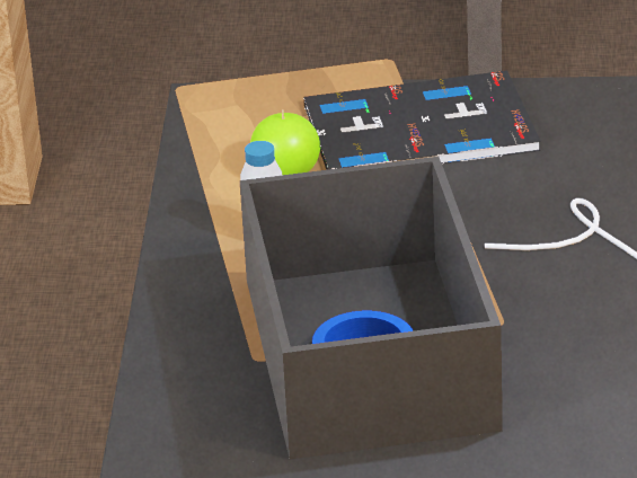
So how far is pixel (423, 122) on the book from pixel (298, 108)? 0.15 m.
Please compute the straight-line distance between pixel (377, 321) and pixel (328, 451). 0.19 m.
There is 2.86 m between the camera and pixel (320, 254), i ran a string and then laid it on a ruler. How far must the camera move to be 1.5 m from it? 1.36 m.
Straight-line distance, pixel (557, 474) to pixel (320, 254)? 0.4 m.
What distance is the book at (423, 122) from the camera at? 3.1 m.
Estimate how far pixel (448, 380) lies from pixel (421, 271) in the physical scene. 0.28 m.
